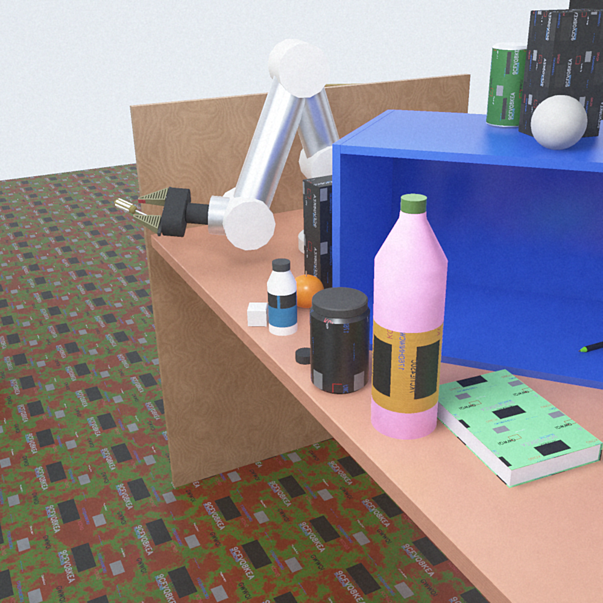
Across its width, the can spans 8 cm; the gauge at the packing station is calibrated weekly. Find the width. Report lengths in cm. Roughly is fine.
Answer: 8 cm
